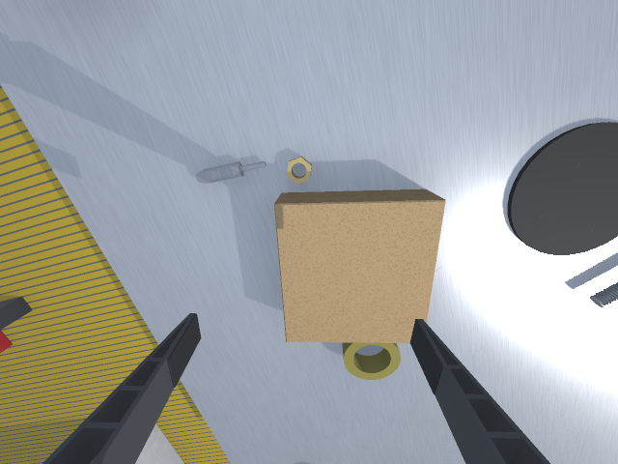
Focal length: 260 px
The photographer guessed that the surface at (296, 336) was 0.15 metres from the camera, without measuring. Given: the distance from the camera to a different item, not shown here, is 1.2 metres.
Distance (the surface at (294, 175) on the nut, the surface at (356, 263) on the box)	0.075 metres
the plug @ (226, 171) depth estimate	0.178 metres
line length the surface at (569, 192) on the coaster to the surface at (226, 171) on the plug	0.237 metres
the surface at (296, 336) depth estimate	0.197 metres
